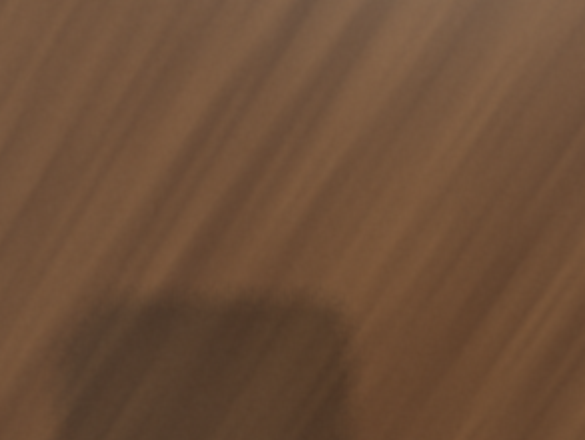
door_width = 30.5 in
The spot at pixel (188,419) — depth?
7.4 in
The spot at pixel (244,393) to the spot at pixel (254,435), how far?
0.3 in
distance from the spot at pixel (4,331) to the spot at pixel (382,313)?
2.4 in
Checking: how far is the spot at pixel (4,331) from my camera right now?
7.3 in
